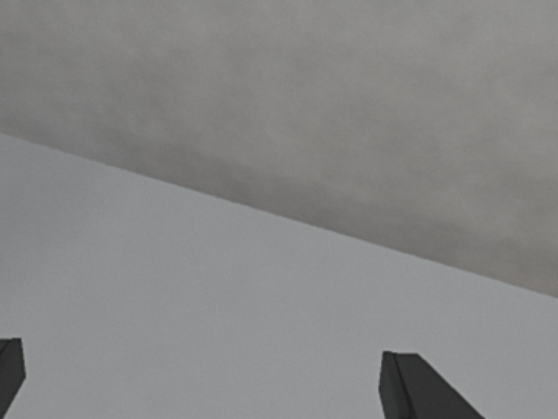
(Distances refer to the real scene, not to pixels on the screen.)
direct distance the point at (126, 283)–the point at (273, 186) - 32.5 centimetres
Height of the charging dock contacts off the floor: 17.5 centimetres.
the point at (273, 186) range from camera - 71.9 centimetres
